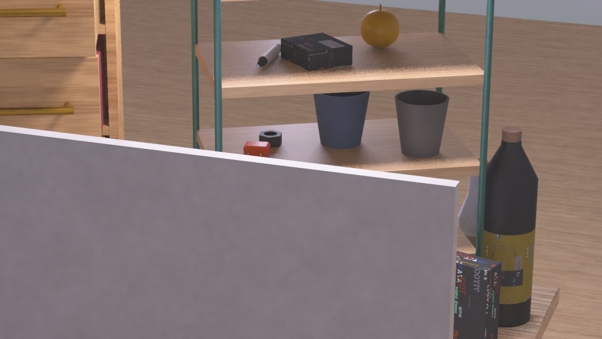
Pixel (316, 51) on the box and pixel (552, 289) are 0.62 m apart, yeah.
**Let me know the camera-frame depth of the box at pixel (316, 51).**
2.26 m

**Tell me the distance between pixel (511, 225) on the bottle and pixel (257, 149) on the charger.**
0.4 m

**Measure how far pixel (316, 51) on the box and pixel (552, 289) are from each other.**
0.62 m

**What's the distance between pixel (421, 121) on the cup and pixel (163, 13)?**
4.57 m

